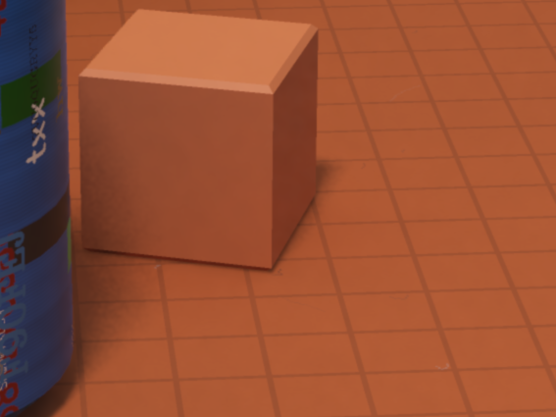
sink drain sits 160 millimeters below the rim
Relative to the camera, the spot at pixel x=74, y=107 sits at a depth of 574 millimeters.
